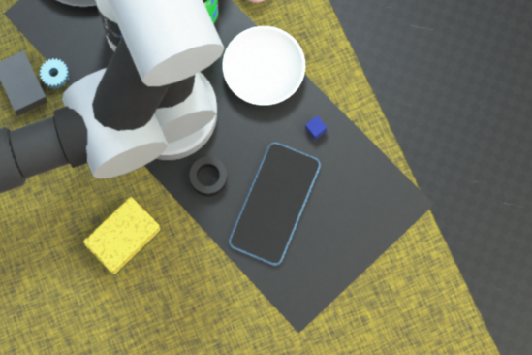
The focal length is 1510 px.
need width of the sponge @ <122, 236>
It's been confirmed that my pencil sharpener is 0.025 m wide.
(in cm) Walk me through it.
Distance ≈ 203.9 cm
Endpoints: (106, 219), (138, 252)
Span in the image = √((138 − 106)² + (252 − 219)²) = 46 px
Physical span = distance × span in the image ÷ focal length = 203.9 × 46 ÷ 1510 = 6.2 cm
